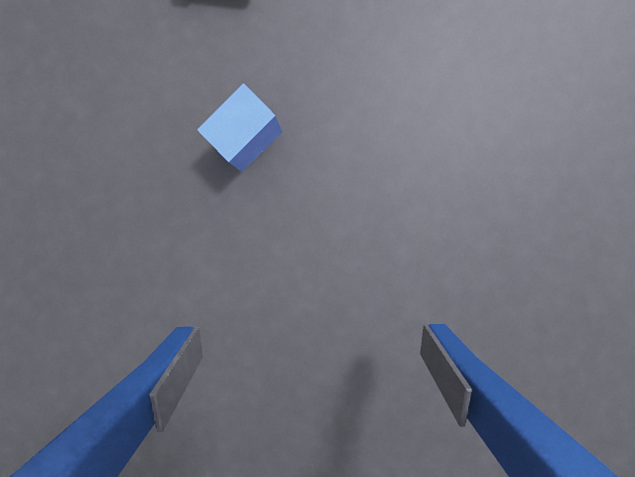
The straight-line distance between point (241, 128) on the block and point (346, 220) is 7.1 cm.
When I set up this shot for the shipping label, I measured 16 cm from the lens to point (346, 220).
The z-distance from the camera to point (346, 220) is 16 cm.
